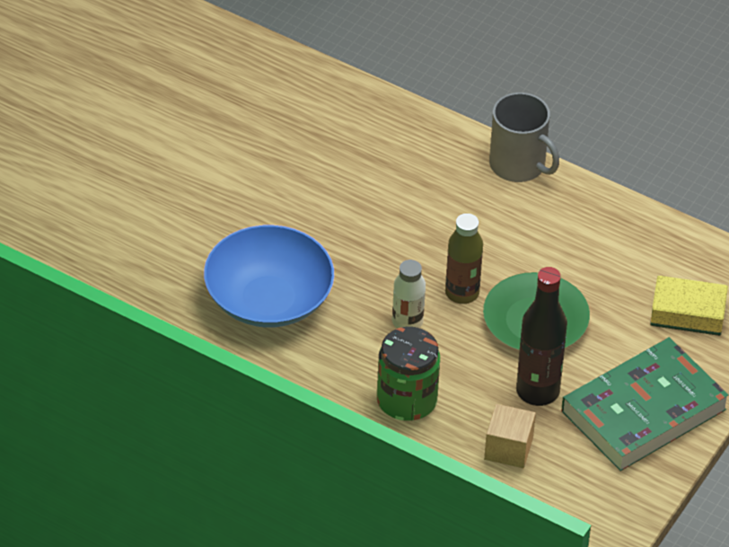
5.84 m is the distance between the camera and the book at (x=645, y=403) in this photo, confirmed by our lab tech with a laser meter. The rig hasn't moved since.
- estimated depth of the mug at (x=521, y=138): 6.12 m
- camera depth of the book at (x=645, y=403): 5.84 m
